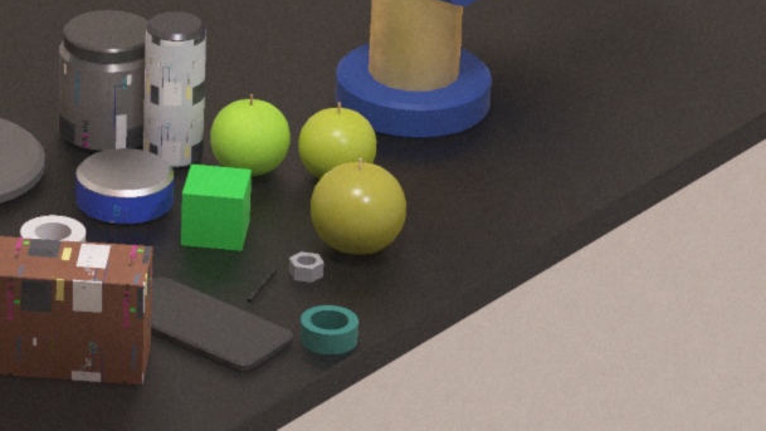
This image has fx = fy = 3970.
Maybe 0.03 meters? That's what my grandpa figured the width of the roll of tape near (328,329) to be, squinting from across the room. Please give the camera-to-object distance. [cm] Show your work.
Real size ≈ 4.6 cm
Edges: (301, 329), (357, 329)
Apparent size = 357 - 301 = 56 px
Depth = focal length * real size / apparent size = 3970 * 4.6 / 56 = 326.1 cm
